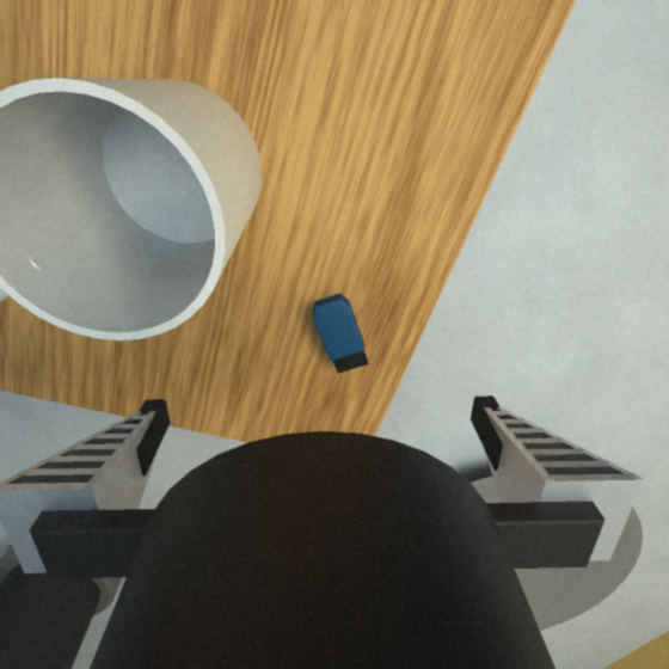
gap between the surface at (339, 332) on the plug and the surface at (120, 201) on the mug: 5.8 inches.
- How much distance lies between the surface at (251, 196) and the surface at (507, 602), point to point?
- 7.7 inches.
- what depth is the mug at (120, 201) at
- 10.1 inches.
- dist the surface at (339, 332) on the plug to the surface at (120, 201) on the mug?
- 5.8 inches.
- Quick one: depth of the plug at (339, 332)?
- 11.4 inches.
